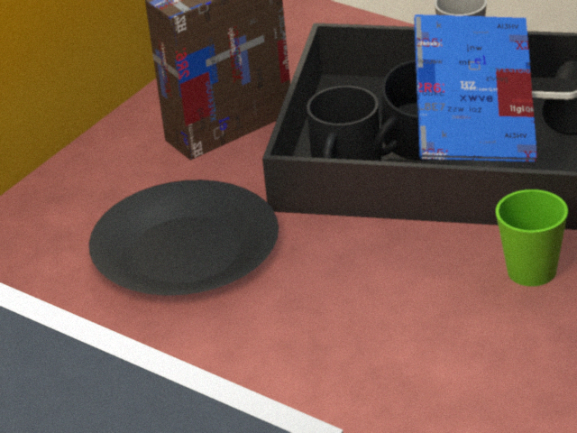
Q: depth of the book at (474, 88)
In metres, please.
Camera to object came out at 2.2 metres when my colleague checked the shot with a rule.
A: 2.2 metres
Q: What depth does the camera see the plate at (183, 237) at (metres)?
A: 2.18 metres
